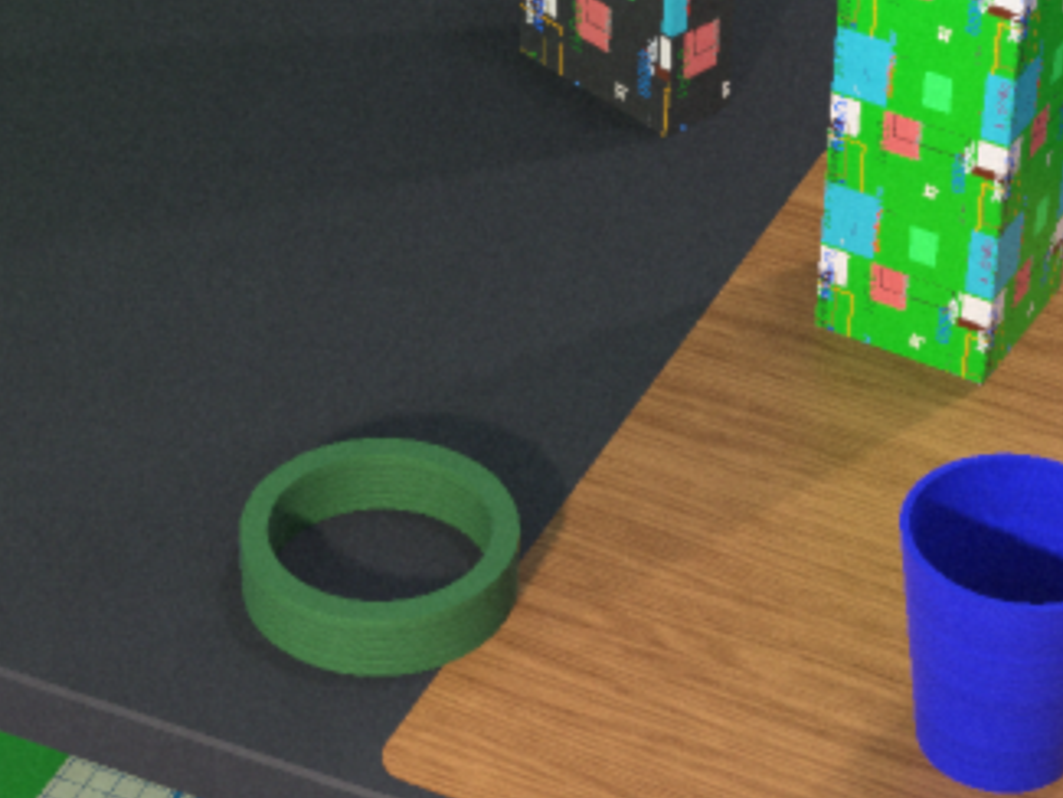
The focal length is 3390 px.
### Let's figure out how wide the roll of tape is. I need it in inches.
Probably around 3.6 inches.

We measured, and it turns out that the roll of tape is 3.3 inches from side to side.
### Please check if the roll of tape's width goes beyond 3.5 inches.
no

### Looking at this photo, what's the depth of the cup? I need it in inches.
The depth is 37.2 inches.

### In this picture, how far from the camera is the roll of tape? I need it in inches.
39.8 inches from the camera.

